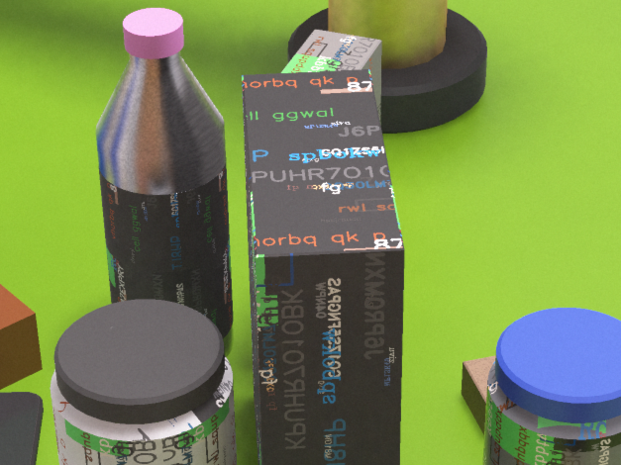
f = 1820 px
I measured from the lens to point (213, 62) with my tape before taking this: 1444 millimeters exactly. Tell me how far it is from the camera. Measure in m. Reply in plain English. Point (213, 62) is at a depth of 1.444 meters.
